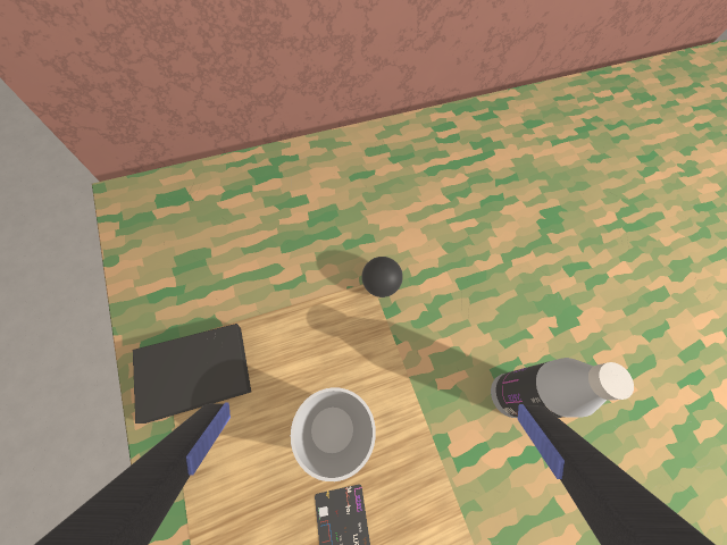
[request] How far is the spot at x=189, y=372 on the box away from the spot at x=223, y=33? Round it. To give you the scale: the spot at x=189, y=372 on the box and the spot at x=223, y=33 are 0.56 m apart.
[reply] 0.56 m.
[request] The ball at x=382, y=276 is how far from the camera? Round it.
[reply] About 0.55 m.
